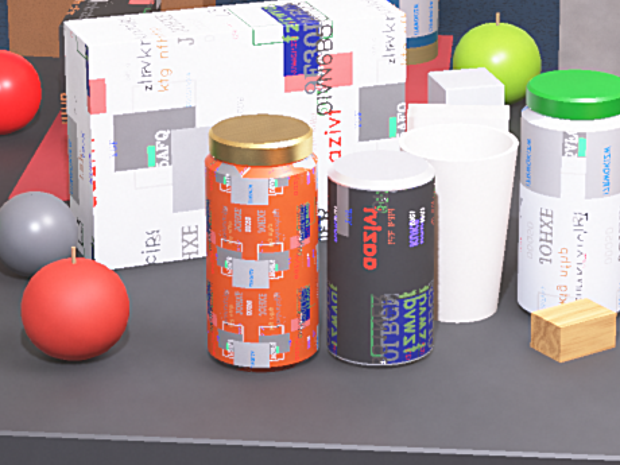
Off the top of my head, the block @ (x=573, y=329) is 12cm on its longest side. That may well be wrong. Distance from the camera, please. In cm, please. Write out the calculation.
Actual size ~ 5.4 cm
Edge pixels: (531, 341), (614, 318)
Apparent size = sqrt((614 - 531)**2 + (341 - 318)**2) = 86 px
Focal length ~ 2570 px
Distance = focal length * actual size / apparent size = 2570 * 5.4 / 86 = 161.4 cm
